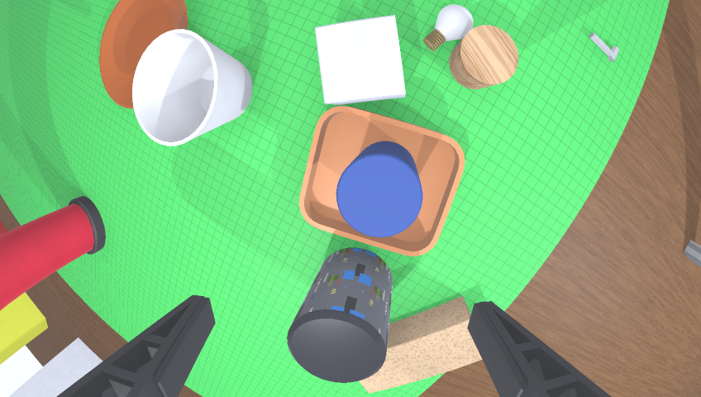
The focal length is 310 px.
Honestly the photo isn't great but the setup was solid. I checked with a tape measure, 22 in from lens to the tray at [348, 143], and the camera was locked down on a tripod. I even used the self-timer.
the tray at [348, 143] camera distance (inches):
22
